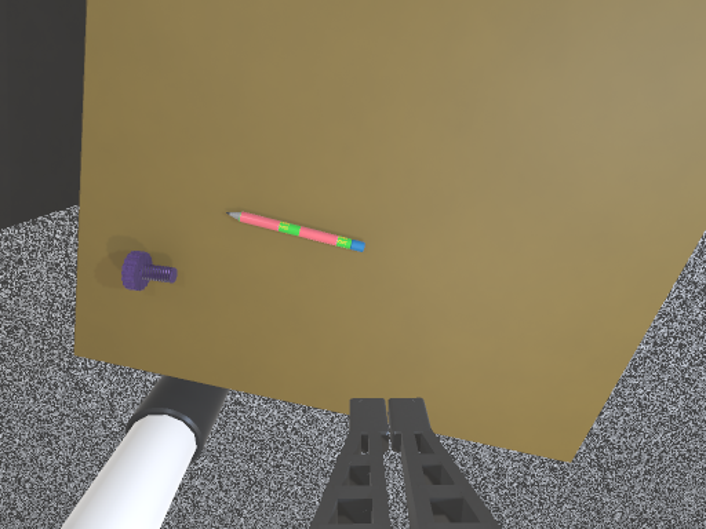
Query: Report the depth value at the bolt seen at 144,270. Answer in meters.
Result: 0.391 meters
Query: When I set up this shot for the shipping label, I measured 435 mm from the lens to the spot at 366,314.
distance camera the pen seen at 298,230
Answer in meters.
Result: 0.393 meters
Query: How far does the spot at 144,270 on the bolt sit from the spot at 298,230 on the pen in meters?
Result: 0.152 meters
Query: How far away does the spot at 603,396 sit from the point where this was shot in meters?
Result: 0.47 meters
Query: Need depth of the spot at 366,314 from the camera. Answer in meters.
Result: 0.435 meters
